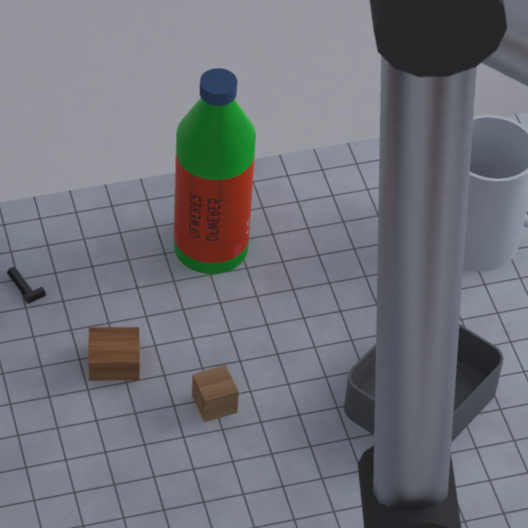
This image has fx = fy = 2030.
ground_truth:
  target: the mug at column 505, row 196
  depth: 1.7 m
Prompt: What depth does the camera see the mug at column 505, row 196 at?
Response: 1.7 m.

